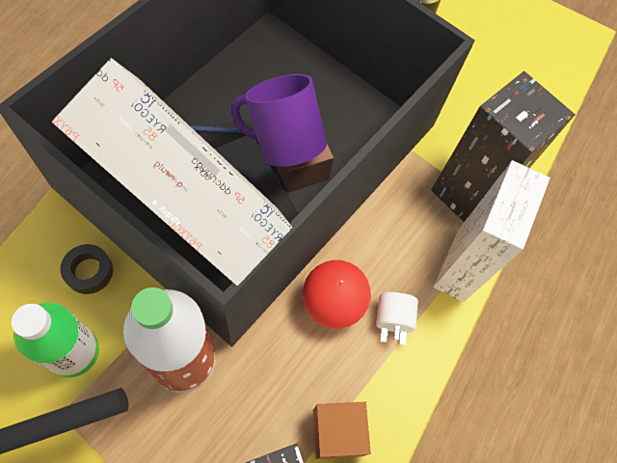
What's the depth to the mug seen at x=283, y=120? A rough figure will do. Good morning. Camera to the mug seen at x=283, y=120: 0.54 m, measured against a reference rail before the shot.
0.54 m
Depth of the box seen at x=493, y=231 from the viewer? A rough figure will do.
0.48 m
